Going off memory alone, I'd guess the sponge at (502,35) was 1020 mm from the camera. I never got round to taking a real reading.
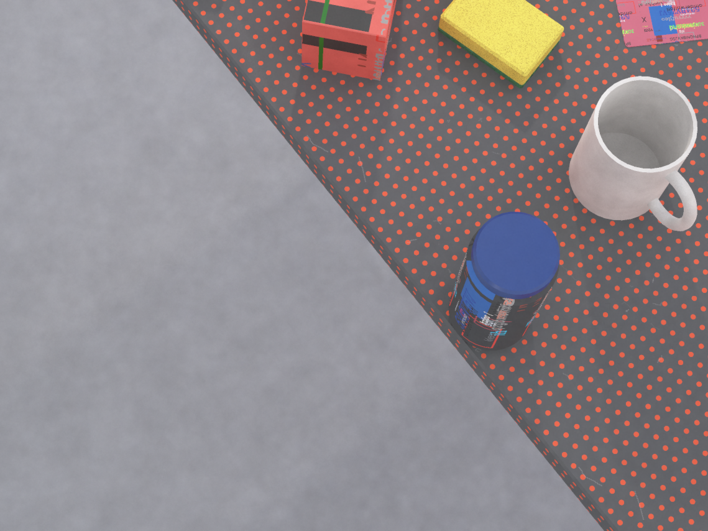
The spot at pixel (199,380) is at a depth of 2106 mm.
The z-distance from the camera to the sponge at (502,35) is 1214 mm.
